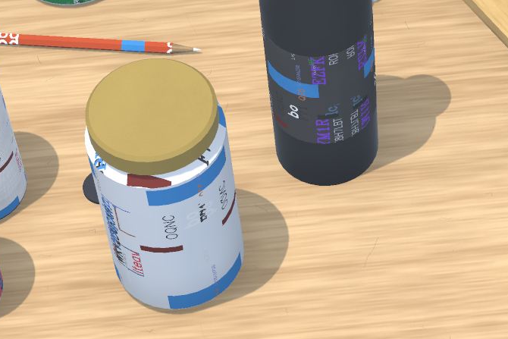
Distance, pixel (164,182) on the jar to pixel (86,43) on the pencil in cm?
23.2 centimetres

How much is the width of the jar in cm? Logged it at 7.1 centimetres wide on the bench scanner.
7.1 centimetres

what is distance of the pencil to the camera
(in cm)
115.1 centimetres

